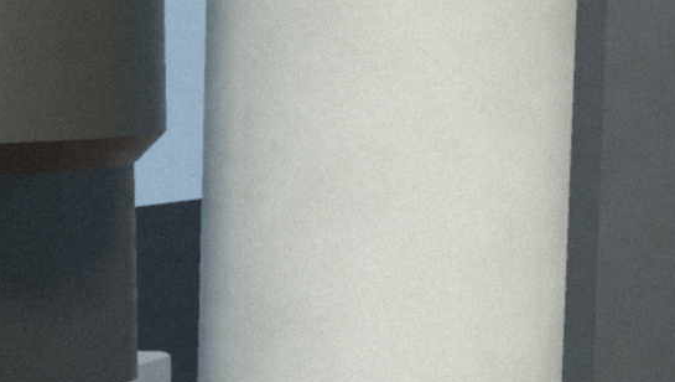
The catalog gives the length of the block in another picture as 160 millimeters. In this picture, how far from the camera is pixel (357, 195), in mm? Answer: It's roughly 550 millimetres from the lens.
